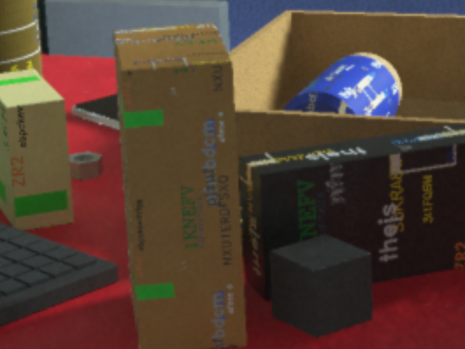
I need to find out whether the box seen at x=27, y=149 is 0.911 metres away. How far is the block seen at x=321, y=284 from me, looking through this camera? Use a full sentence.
The block seen at x=321, y=284 has a depth from the camera of 1.001 metres.
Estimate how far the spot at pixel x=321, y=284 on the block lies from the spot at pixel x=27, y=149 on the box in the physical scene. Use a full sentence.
The direct distance between the spot at pixel x=27, y=149 on the box and the spot at pixel x=321, y=284 on the block works out to 0.282 metres.
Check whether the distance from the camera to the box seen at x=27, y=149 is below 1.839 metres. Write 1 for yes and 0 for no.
1
